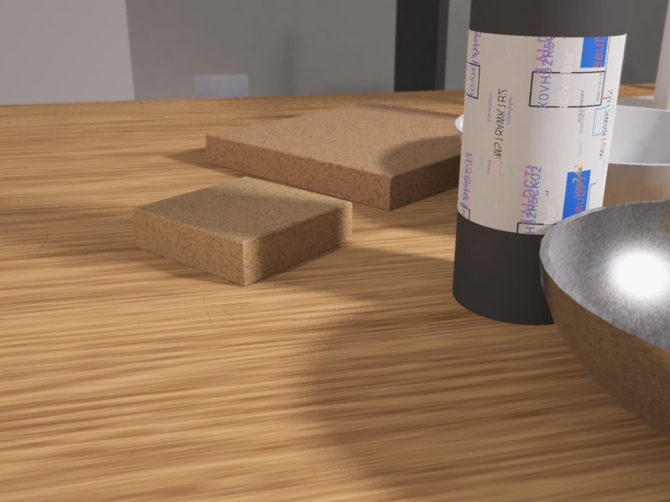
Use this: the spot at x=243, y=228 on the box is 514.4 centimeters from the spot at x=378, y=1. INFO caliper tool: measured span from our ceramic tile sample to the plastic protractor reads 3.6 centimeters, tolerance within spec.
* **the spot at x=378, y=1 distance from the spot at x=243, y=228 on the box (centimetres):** 514.4
